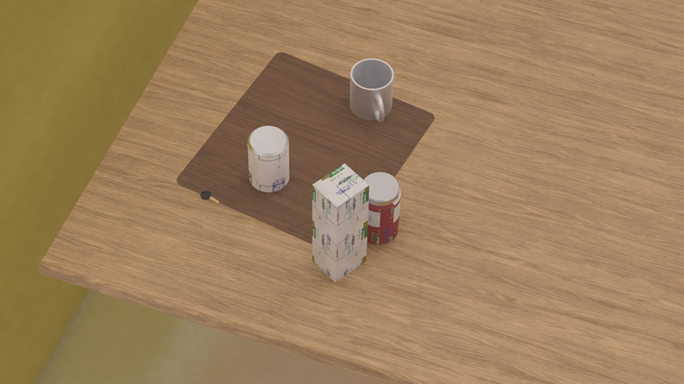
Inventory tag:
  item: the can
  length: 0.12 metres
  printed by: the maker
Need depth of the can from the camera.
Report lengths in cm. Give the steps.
Physical size = 12.0 cm, as given
Opposite edges: (267, 125), (270, 192)
Apparent size = √((270 - 267)² + (192 - 125)²) = 67 px
Focal length ≈ 1650 px
Depth = focal length · physical size / apparent size = 1650 · 12.0 / 67 = 295.5 cm
